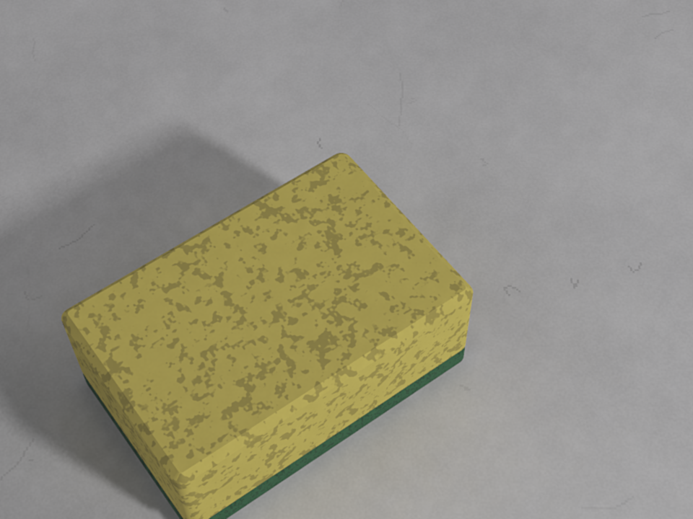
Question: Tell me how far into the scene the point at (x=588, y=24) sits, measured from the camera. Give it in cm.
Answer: approximately 40.2 centimetres

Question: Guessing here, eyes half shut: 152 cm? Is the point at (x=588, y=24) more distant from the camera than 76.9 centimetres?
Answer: no

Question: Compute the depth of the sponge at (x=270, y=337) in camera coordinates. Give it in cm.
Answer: approximately 29.8 centimetres

